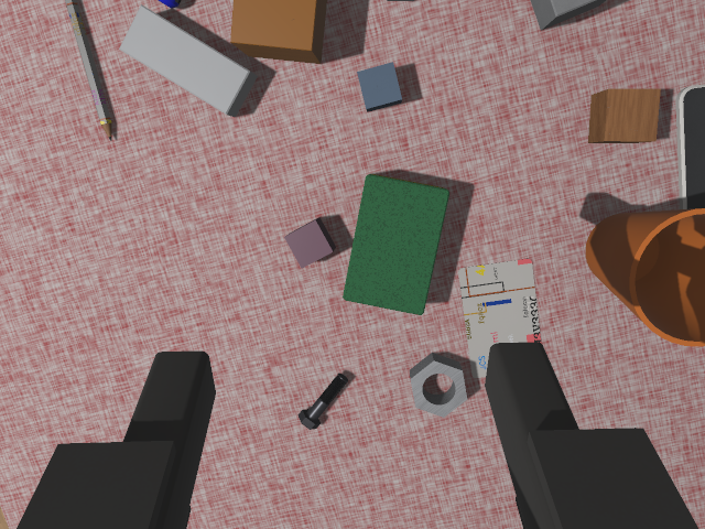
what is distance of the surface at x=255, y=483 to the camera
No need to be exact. 49 centimeters
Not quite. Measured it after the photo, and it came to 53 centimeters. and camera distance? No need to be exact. 53 centimeters
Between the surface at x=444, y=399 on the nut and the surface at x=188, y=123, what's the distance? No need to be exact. 30 centimeters
